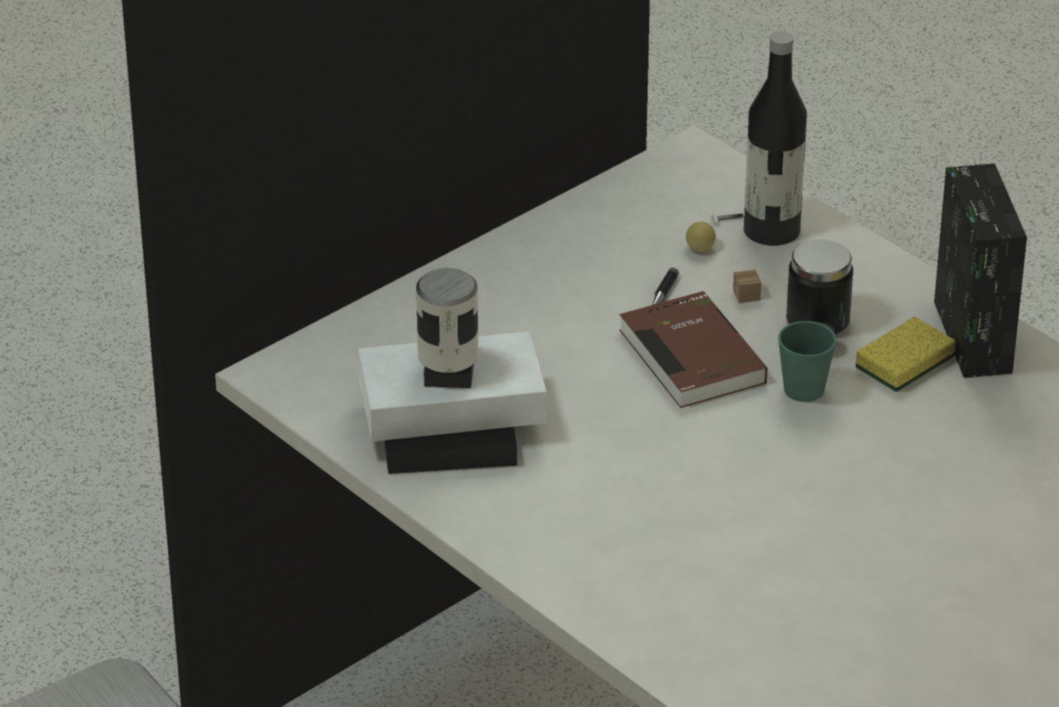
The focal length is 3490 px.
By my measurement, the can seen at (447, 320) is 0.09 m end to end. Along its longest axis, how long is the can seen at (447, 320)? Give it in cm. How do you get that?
Real size ≈ 9.0 cm (as stated)
Answer: 9.0 cm
